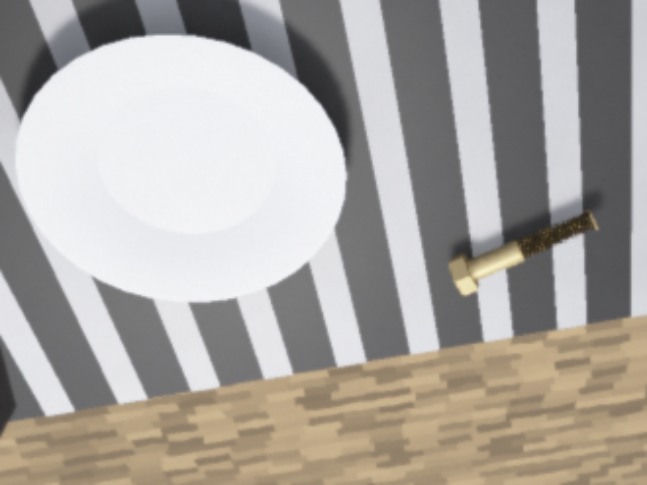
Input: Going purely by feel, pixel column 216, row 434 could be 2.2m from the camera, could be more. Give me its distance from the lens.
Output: about 1.924m
